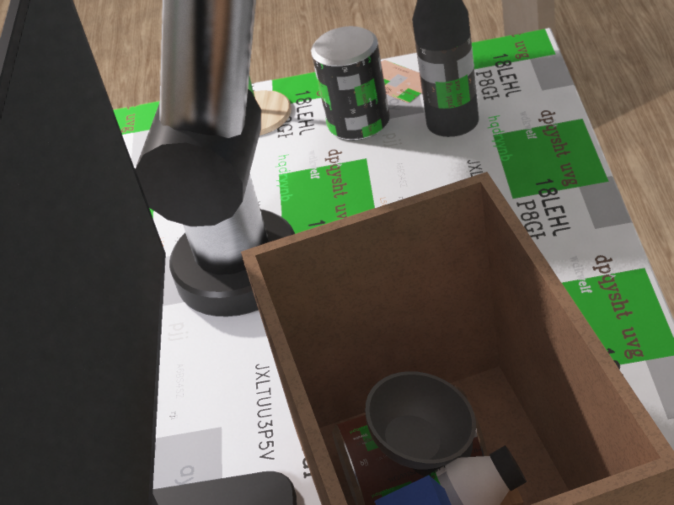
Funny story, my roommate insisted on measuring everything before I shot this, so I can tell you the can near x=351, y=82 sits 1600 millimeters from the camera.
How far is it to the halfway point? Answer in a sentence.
It works out to 800 millimeters.
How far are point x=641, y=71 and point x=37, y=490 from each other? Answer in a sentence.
It comes to 2713 millimeters.
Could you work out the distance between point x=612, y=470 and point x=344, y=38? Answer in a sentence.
It comes to 829 millimeters.
